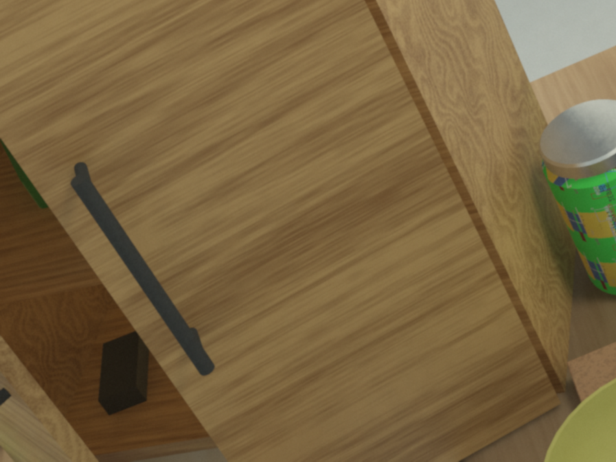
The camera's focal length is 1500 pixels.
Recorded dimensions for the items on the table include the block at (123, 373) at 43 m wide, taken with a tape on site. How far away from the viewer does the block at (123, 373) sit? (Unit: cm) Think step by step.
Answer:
43 m can't be right, so I'll go by the picture.
Real size: about 4.3 cm
Edges: (100, 372), (147, 374)
Apparent size = sqrt((147 - 100)^2 + (374 - 372)^2) = 47 px
Depth = focal length * real size / apparent size = 1500 * 4.3 / 47 = 137.2 cm
